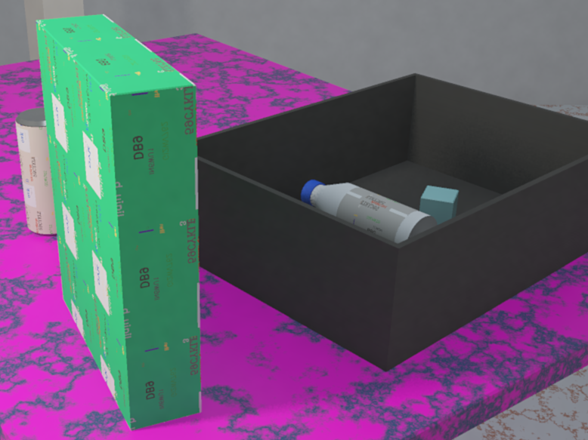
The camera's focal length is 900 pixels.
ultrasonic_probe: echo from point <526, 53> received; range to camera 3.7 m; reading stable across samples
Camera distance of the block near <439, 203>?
Around 1.004 m.
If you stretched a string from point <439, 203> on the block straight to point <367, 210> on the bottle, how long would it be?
Around 0.099 m.
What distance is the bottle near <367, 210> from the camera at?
Around 0.951 m.
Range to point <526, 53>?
3.7 m.
